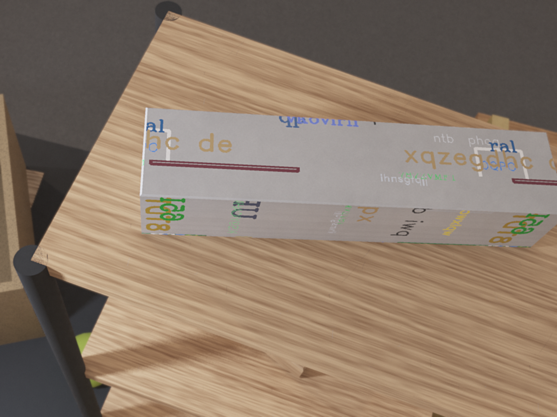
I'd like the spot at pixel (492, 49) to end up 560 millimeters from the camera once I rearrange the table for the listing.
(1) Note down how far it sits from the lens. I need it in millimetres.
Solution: 2368 millimeters
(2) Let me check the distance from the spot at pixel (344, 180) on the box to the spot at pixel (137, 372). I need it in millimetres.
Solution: 254 millimeters
